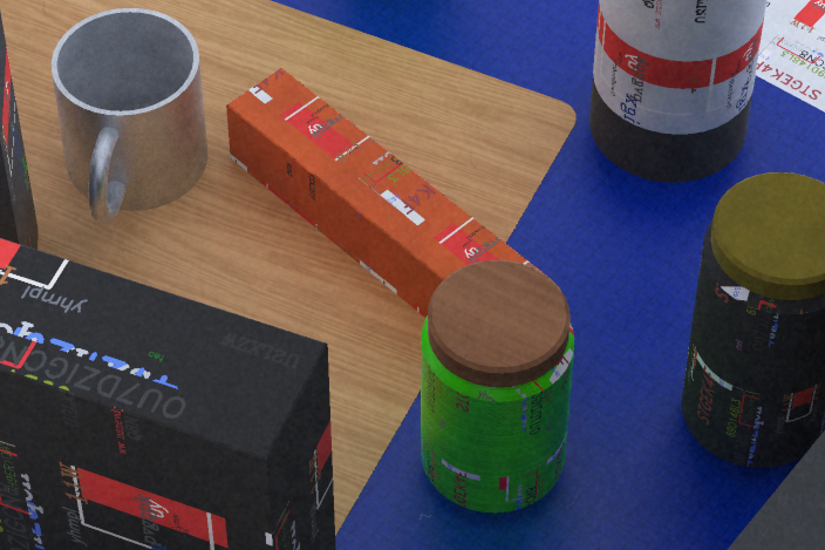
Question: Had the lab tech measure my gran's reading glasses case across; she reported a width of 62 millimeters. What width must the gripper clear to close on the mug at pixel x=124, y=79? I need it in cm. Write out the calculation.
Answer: Distance ≈ 133.6 cm
Edges: (59, 124), (202, 102)
Size in the image = sqrt((202 - 59)^2 + (124 - 102)^2) = 145 px
Focal length ≈ 2510 px
Physical size = distance * size in the image / focal length = 133.6 * 145 / 2510 = 7.7 cm
